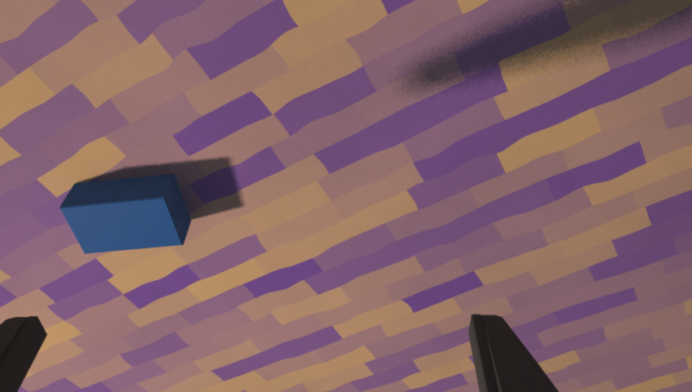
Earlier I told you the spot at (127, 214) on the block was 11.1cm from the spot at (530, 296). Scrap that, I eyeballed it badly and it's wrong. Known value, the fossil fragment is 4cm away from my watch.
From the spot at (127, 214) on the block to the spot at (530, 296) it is 14.7cm.
